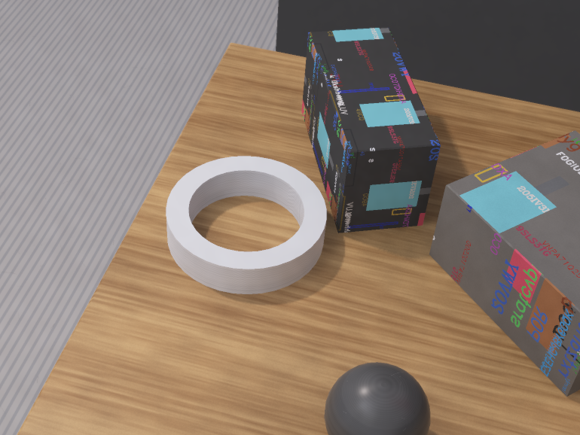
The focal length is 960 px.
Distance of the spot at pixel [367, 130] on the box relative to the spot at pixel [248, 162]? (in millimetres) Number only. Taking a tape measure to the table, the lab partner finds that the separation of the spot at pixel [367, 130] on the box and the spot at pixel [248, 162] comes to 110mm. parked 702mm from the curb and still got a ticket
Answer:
110
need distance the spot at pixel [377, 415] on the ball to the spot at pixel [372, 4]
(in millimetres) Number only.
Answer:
698
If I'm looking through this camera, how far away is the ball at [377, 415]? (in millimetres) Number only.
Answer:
582
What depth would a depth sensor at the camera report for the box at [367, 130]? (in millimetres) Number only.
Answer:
732
